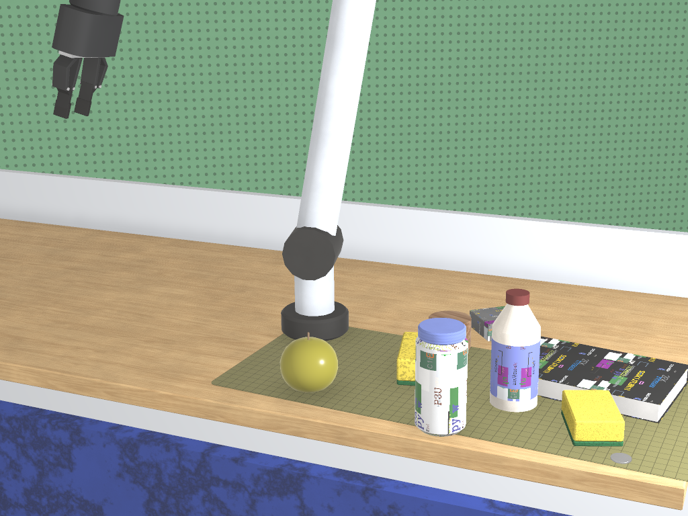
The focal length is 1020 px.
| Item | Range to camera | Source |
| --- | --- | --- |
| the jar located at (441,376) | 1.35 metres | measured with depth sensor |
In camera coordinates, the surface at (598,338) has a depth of 1.72 metres.
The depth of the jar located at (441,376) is 1.35 metres.
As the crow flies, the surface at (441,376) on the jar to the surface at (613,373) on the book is 0.31 metres.
